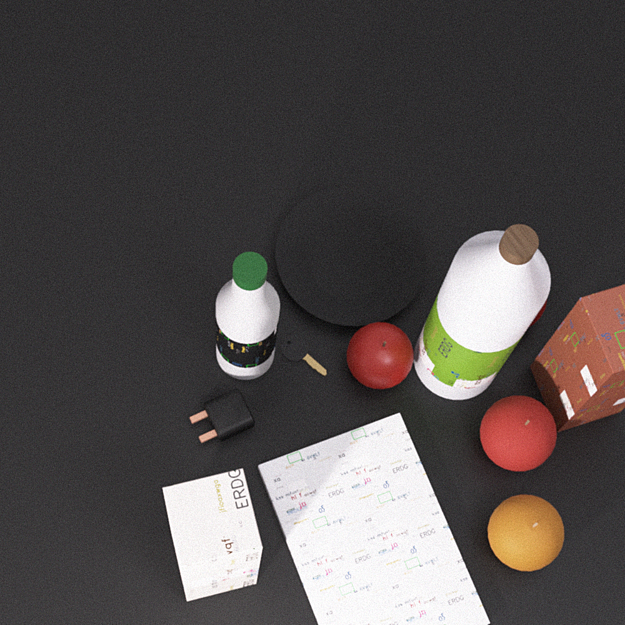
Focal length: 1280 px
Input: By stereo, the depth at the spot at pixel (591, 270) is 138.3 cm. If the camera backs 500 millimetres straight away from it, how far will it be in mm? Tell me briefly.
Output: It works out to 1883 millimetres.
